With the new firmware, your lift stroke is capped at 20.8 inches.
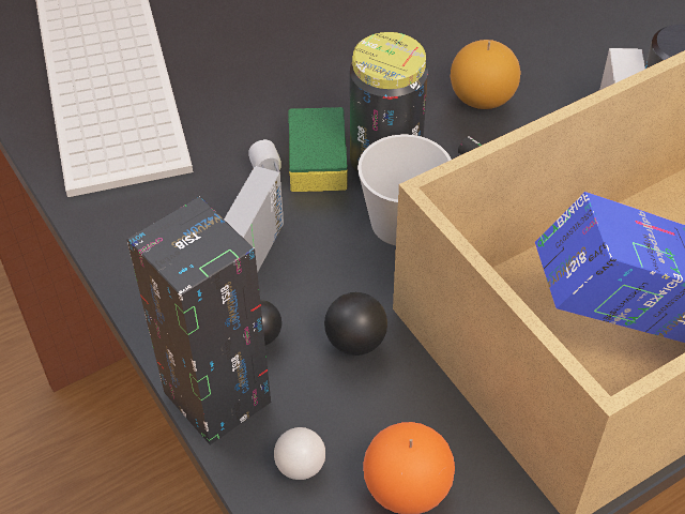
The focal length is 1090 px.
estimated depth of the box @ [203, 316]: 31.7 inches
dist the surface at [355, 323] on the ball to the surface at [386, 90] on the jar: 9.1 inches
